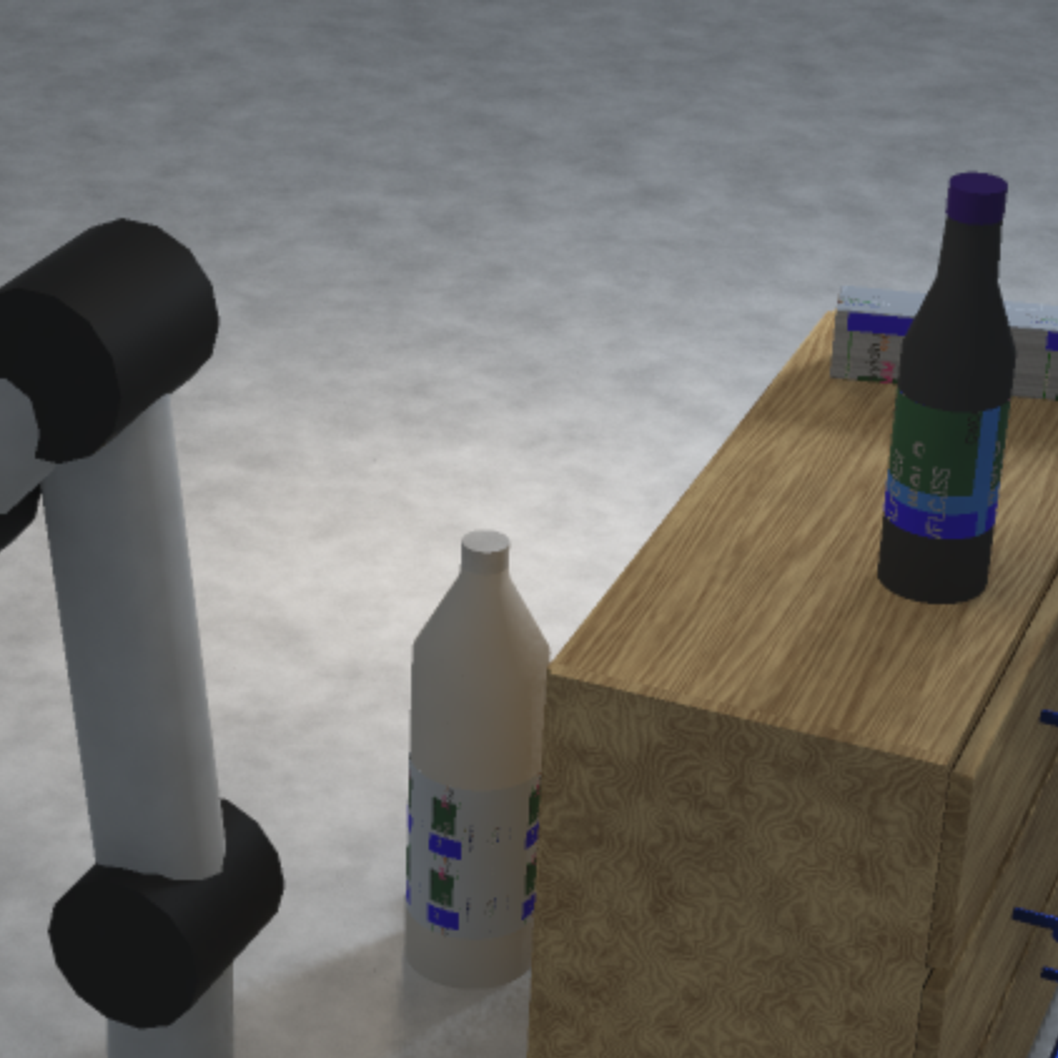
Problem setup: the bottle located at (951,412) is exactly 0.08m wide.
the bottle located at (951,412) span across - 0.08m
